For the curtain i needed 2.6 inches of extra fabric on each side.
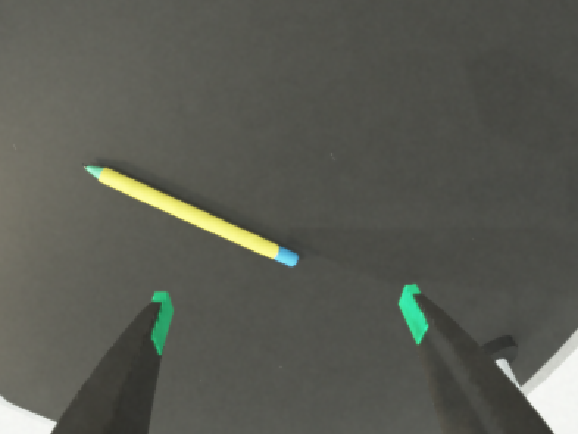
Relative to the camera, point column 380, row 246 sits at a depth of 7.4 inches.
